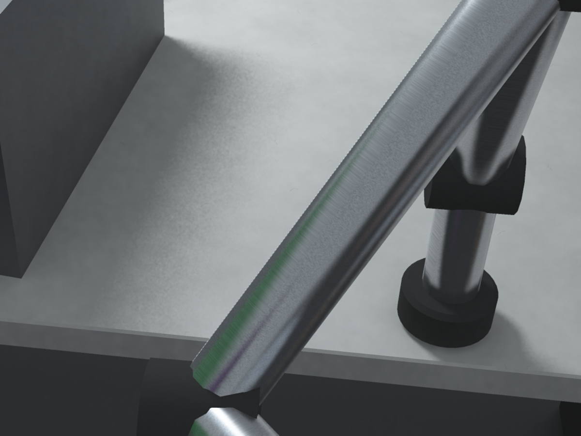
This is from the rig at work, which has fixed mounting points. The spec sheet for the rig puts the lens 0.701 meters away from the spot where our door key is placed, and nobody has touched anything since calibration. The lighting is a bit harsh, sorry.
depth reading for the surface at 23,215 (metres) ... 0.81
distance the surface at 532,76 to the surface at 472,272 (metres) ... 0.208
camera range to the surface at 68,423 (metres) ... 1.678
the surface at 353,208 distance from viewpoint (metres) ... 0.529
